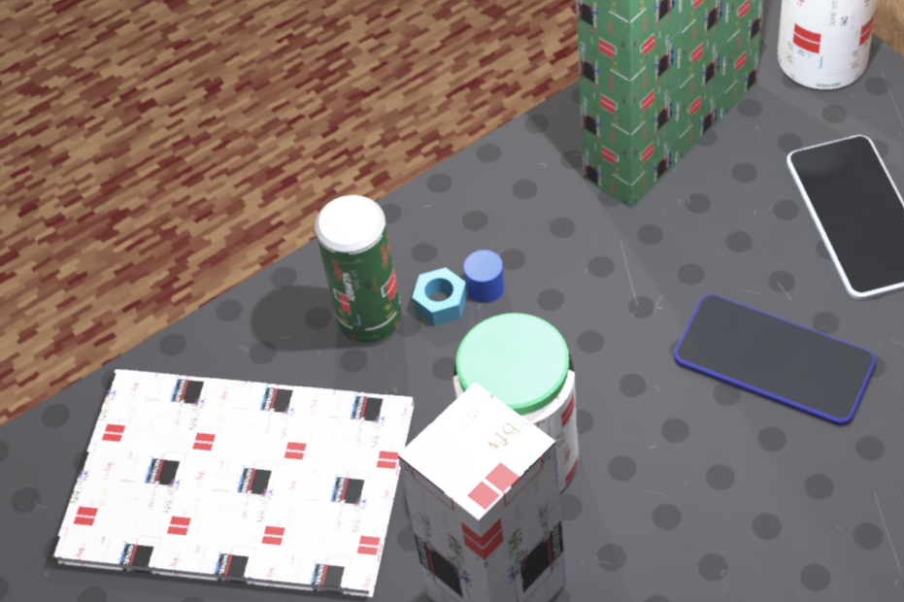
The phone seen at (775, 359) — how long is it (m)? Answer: ~0.15 m
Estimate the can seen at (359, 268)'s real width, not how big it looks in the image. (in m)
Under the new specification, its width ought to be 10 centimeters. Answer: ~0.05 m
